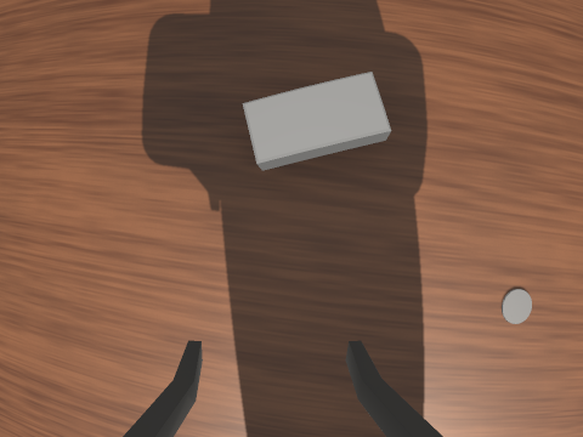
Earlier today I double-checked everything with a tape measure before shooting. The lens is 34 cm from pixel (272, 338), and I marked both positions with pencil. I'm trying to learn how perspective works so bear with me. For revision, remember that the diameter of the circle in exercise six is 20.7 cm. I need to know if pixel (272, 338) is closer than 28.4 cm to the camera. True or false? false
